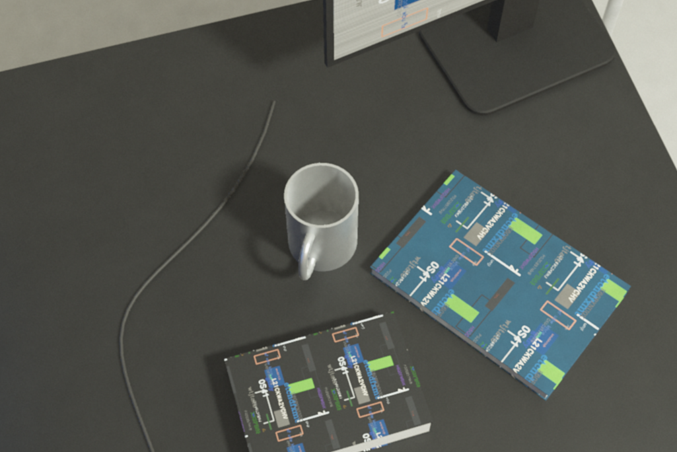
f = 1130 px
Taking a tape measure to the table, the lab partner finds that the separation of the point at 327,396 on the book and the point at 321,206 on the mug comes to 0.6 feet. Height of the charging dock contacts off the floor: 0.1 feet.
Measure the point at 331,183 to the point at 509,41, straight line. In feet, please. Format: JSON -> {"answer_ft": 0.8}
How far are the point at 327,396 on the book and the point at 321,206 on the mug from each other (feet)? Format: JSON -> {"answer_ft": 0.6}
